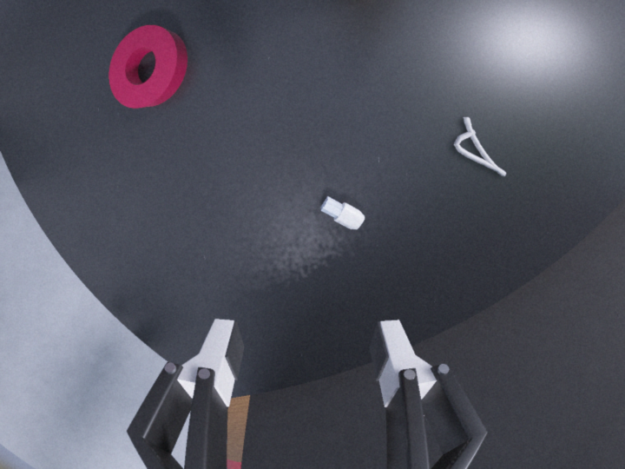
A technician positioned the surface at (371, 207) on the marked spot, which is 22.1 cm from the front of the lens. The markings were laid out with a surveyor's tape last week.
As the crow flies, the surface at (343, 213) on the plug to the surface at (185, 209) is 14.6 cm.
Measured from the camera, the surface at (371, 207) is 22.1 cm away.
